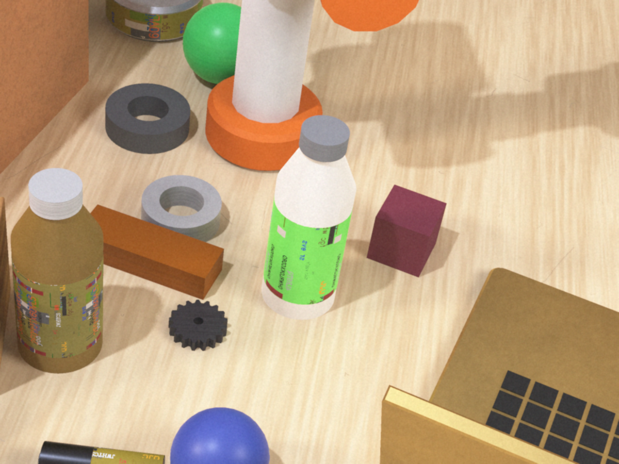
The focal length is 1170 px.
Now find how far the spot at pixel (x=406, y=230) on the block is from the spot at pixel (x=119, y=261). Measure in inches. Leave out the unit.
7.8
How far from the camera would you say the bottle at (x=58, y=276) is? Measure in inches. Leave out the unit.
26.5
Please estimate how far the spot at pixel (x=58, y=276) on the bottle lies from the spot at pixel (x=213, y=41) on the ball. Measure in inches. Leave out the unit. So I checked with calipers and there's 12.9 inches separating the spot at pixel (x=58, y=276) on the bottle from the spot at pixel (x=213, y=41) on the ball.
12.9
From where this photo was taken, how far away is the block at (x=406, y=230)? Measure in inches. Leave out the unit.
33
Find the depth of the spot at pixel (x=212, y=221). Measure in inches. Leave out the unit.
33.5
